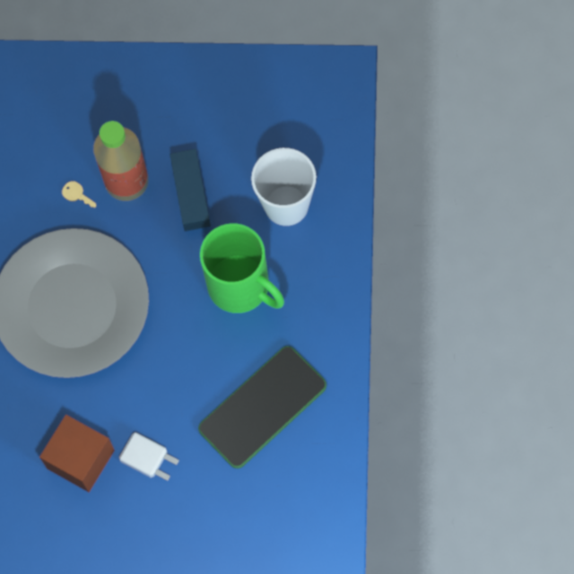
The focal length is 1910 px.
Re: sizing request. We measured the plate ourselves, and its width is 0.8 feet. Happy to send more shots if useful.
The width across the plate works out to 0.8 feet.
